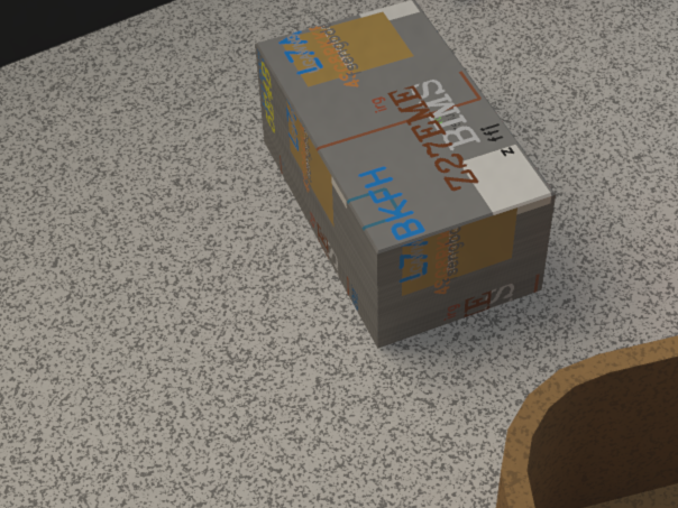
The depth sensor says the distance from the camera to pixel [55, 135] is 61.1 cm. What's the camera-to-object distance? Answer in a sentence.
The depth is 61.1 cm.

